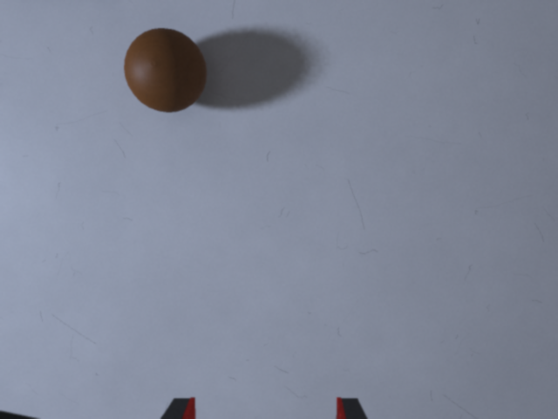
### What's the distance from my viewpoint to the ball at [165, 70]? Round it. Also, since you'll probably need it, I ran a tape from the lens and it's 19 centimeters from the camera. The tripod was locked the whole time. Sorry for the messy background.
19 centimeters

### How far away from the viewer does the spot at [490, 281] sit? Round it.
24 centimeters

